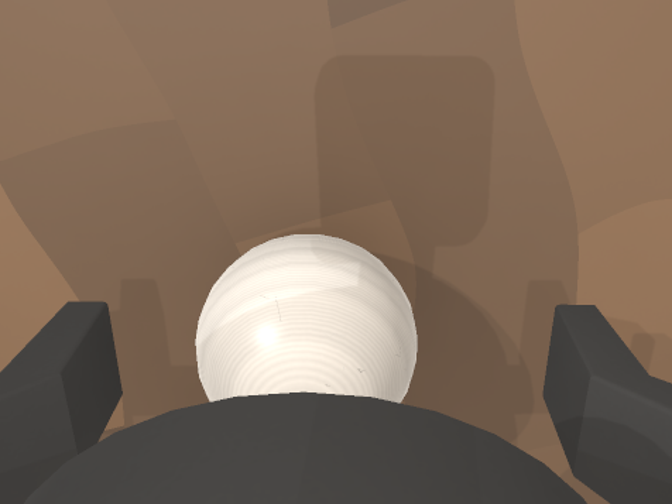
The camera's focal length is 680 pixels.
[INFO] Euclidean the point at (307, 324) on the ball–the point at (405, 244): 4.2 centimeters.
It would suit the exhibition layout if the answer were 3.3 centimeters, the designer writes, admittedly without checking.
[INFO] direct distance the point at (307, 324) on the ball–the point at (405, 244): 4.2 centimeters.
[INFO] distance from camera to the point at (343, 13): 12.8 centimeters.
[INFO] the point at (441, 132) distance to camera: 13.8 centimeters.
